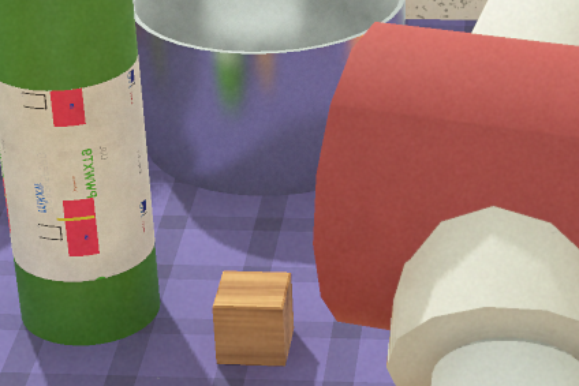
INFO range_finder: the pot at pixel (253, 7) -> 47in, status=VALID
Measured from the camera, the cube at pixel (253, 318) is 36.3in away.
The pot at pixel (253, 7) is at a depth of 47in.
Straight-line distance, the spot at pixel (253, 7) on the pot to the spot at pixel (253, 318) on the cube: 12.7in.
